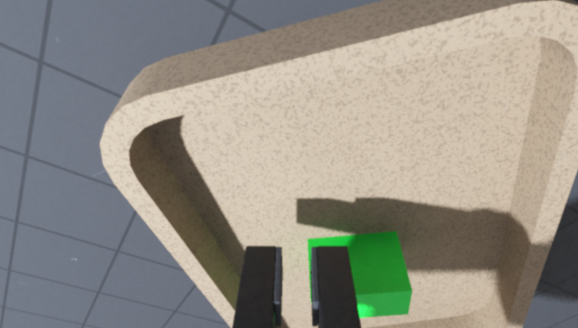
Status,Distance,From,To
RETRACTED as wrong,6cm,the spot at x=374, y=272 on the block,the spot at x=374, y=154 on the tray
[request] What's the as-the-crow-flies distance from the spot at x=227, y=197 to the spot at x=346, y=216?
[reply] 5cm
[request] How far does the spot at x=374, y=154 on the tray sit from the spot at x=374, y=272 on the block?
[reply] 5cm
